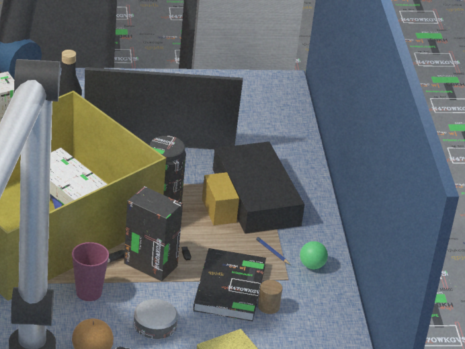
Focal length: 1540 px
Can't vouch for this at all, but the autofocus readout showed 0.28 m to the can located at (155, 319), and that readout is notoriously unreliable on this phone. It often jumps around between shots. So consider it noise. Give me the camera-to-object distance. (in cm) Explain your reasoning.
Real size ≈ 8.4 cm
Opposite edges: (133, 317), (177, 320)
Size in pixels = √((177 - 133)² + (320 - 317)²) = 44 px
Depth = focal length · real size / size in pixels = 1540 · 8.4 / 44 = 294.0 cm
